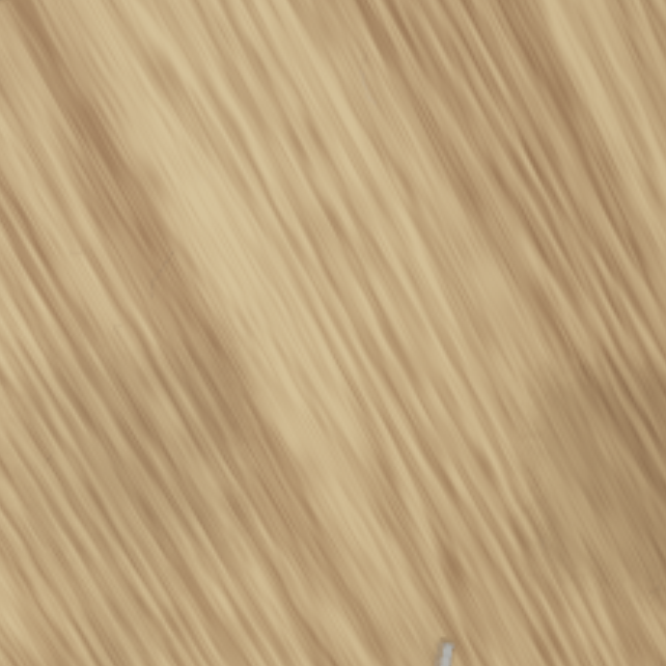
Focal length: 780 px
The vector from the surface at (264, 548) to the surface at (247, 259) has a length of 80 mm.
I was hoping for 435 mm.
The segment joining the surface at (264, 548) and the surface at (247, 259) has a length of 80 mm.
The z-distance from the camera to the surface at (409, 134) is 209 mm.
